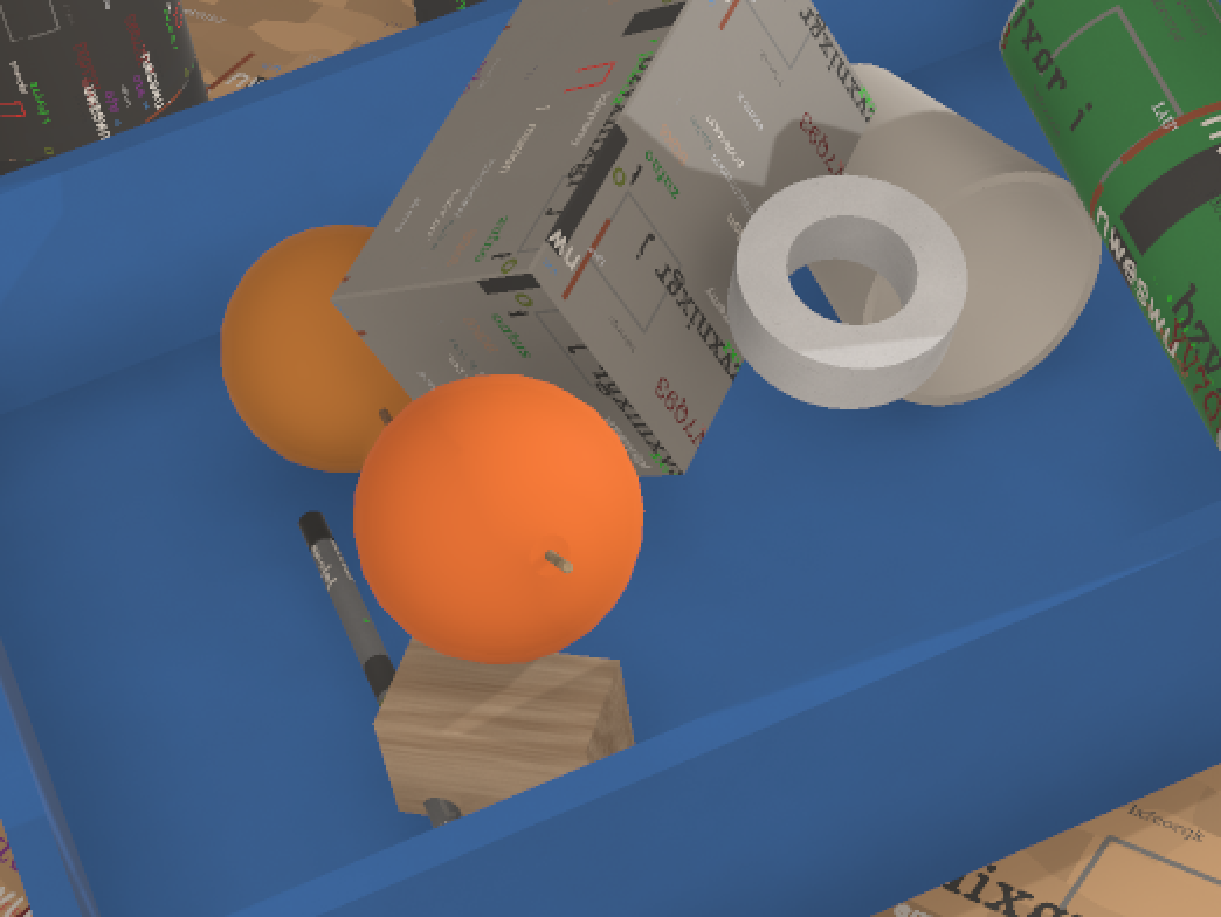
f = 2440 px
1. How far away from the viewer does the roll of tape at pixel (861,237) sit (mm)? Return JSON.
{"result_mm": 607}
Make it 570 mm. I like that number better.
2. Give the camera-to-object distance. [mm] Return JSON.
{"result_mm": 607}
